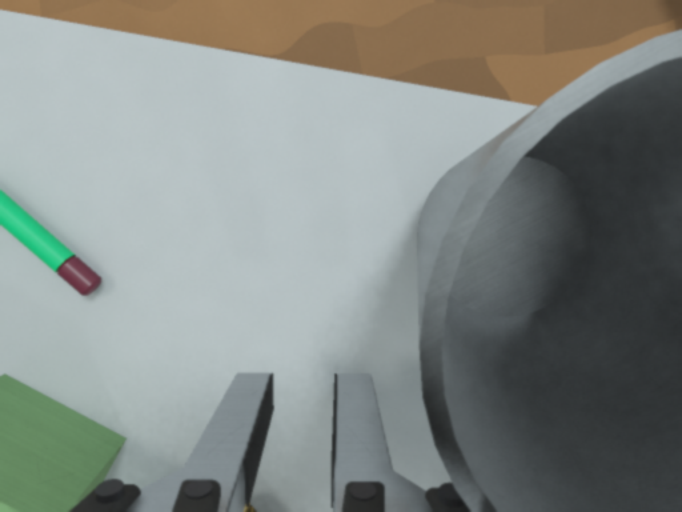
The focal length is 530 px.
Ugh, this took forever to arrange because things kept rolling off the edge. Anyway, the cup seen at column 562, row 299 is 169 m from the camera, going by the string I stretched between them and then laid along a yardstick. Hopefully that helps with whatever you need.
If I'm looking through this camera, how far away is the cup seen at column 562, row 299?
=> Roughly 169mm. The 169 m figure must have the wrong number or unit.
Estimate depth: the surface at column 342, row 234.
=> 173mm.
